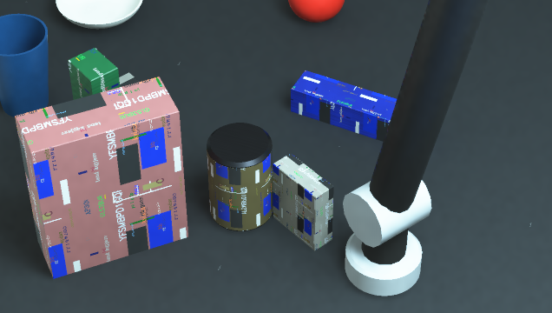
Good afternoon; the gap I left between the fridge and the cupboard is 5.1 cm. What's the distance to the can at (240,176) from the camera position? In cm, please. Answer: 151.4
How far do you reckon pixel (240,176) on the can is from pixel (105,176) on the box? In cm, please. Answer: 15.4
